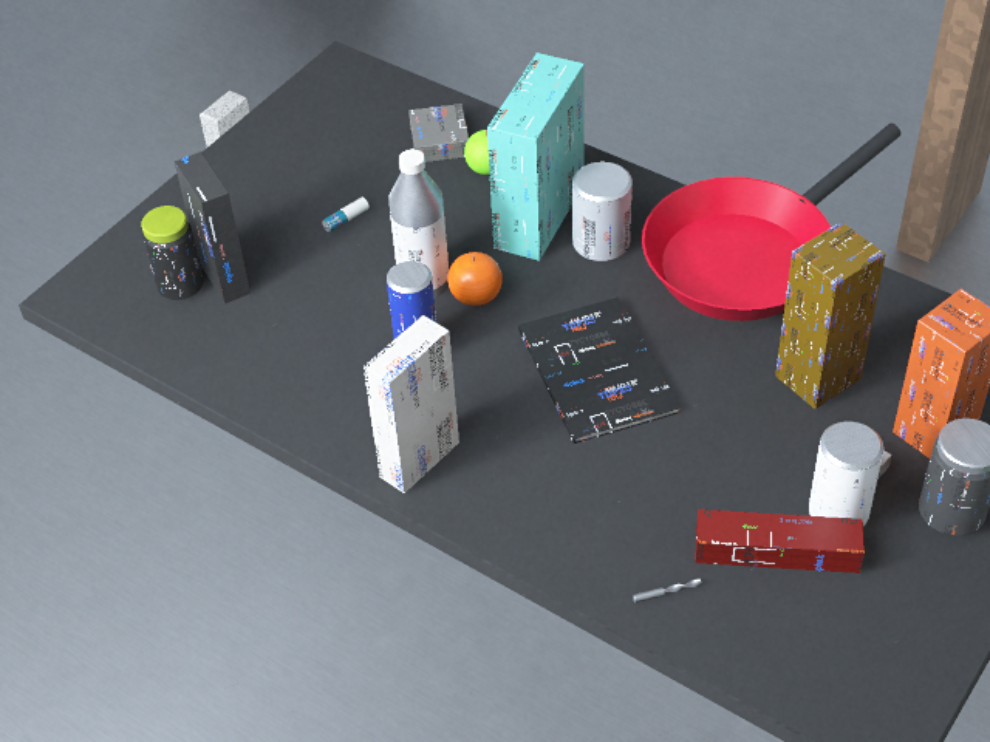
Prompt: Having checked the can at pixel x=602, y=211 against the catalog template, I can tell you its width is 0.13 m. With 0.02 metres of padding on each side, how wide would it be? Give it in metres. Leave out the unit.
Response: 0.17

